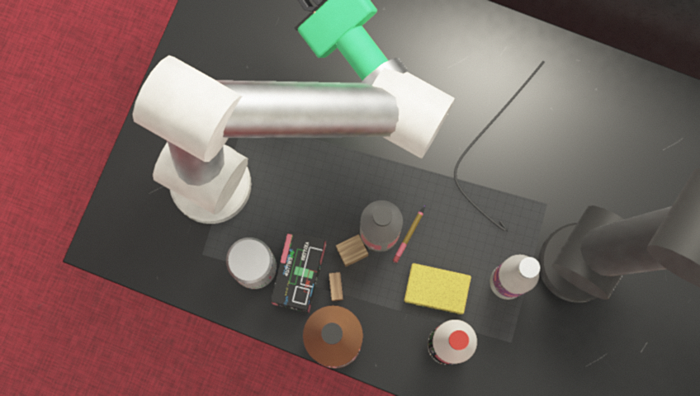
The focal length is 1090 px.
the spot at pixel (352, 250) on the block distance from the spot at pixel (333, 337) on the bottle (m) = 0.32
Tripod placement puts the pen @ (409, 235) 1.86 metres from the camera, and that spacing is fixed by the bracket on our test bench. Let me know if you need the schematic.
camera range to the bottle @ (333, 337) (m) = 1.53
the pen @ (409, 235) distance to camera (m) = 1.86
